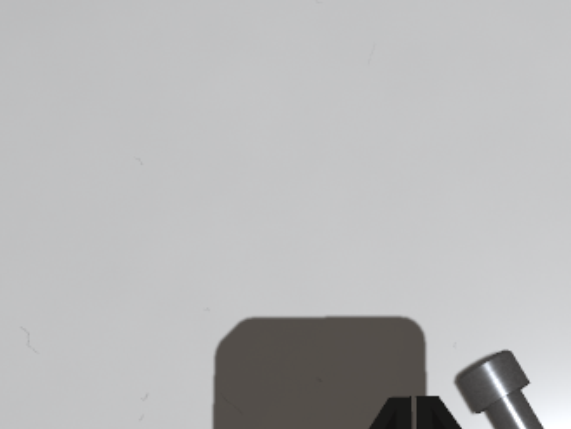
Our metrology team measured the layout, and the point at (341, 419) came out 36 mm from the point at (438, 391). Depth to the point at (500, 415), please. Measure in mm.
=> 244 mm.
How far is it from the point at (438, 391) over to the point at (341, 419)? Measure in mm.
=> 36 mm.
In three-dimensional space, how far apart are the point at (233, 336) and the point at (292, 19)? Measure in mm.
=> 132 mm.
